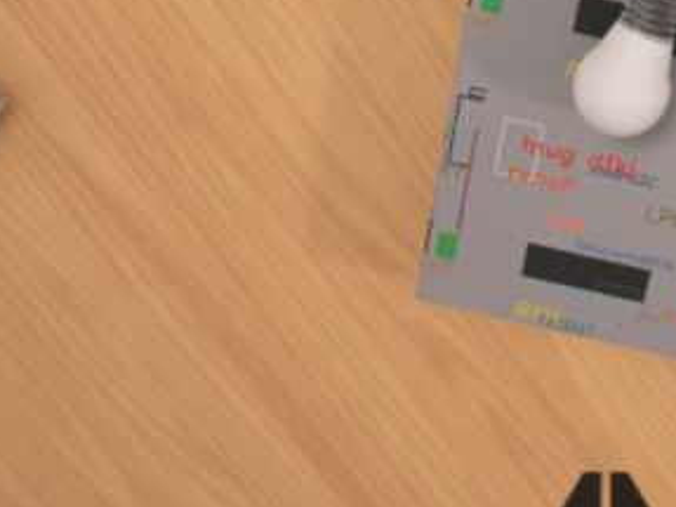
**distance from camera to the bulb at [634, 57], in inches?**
Looks like 12.8 inches.

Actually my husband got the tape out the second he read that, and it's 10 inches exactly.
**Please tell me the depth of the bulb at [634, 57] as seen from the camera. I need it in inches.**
Depth: 10 inches.

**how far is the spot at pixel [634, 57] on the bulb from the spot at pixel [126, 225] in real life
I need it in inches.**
Straight line: 6.3 inches.

